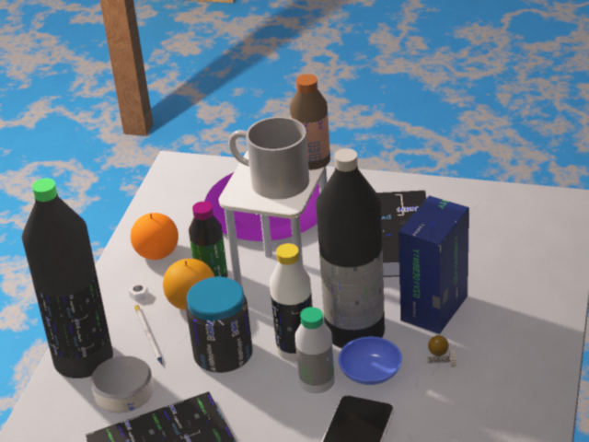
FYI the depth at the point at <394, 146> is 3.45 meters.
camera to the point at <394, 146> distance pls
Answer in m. 3.45 meters.
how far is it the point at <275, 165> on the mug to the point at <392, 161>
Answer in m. It comes to 1.65 meters.
